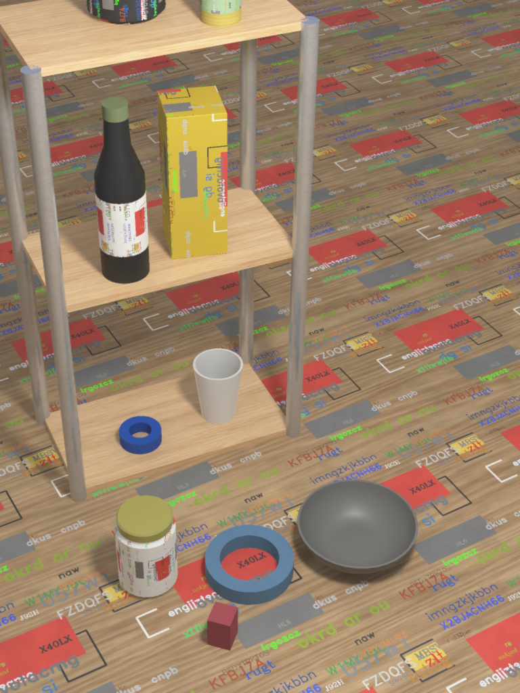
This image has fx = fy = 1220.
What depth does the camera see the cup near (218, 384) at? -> 1.71 m.
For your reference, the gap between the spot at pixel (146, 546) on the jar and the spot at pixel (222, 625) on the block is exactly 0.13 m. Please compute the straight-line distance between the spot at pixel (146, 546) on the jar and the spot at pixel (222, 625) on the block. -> 0.13 m.
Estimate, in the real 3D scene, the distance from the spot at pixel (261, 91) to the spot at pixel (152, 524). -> 1.37 m.
